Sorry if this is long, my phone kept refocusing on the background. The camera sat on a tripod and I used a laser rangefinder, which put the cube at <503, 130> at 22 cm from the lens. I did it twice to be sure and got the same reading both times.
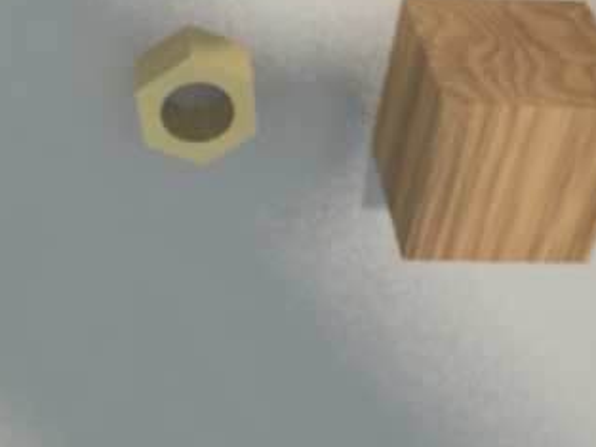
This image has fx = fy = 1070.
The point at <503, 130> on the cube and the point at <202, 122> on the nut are 7.3 cm apart.
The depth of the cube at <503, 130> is 22 cm.
